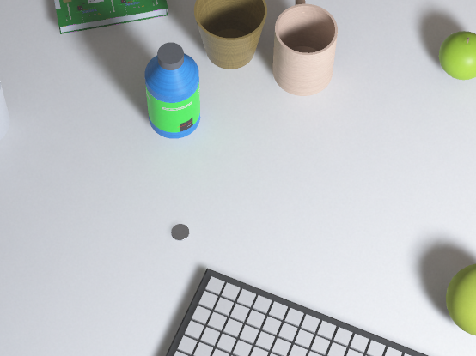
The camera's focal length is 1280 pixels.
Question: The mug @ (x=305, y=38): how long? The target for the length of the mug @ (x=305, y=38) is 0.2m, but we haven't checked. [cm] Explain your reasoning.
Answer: Distance ≈ 156.8 cm
Edges: (298, 95), (309, 4)
Span in the image = √((309 - 298)² + (95 - 4)²) = 92 px
True span = distance · span in the image / focal length = 156.8 · 92 / 1280 = 11.3 cm
